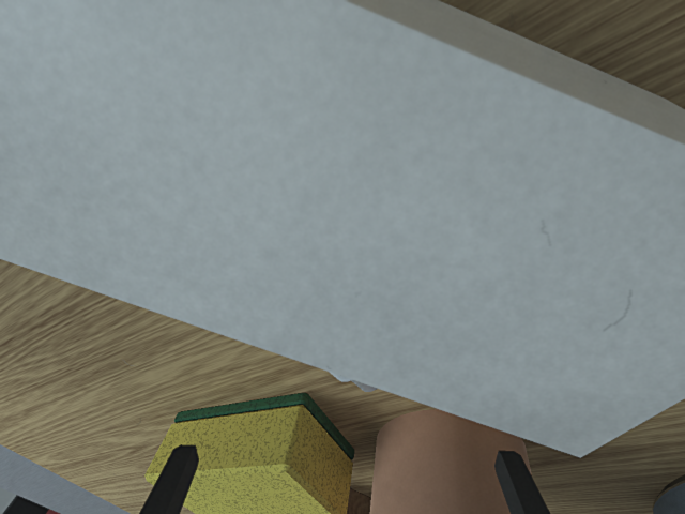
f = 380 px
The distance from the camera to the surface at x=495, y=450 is 16.1cm.
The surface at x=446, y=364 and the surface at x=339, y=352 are 1.8cm apart.
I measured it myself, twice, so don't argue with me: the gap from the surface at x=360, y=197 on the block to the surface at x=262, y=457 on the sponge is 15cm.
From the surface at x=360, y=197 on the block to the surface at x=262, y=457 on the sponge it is 15cm.
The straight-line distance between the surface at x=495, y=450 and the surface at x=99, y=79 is 17.7cm.
